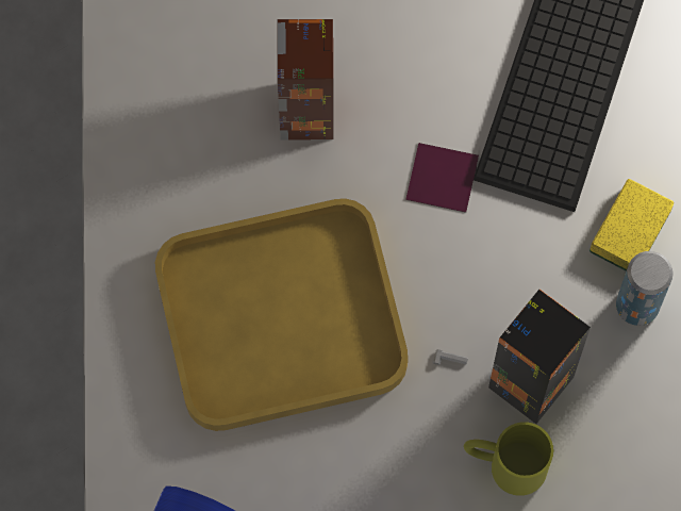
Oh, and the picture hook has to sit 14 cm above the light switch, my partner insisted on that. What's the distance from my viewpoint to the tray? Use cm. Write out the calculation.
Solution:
Actual size: about 27.1 cm
Edges: (170, 339), (391, 288)
Size in pixels = sqrt((391 - 170)^2 + (339 - 288)^2) = 227 px
Focal length: about 2590 px
Depth = focal length * actual size / size in pixels = 2590 * 27.1 / 227 = 309.2 cm
